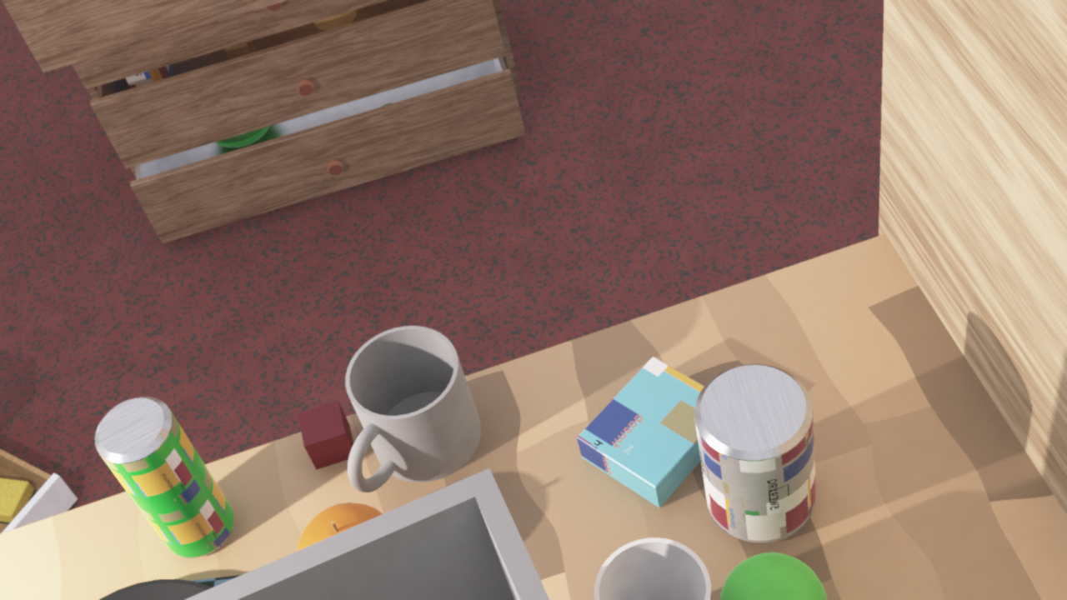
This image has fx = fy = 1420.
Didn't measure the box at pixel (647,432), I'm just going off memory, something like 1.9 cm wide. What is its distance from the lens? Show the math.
True span ~ 9.1 cm
Edges: (613, 477), (697, 382)
Apparent span = sqrt((697 - 613)**2 + (477 - 382)**2) = 127 px
Depth = focal length * true span / apparent span = 1420 * 9.1 / 127 = 101.7 cm
